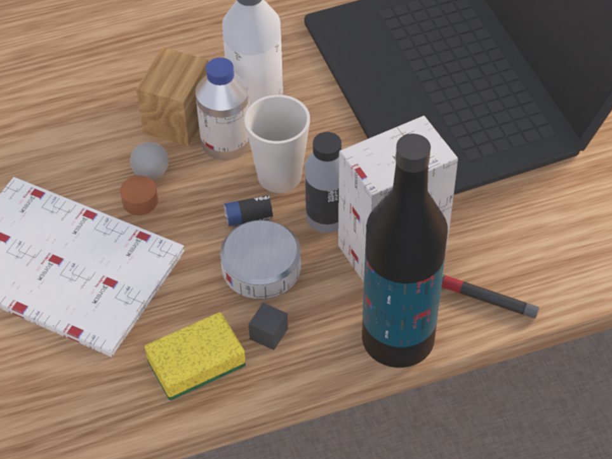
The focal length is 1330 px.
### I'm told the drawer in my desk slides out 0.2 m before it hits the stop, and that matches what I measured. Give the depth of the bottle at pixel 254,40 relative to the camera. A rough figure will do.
Around 1.5 m

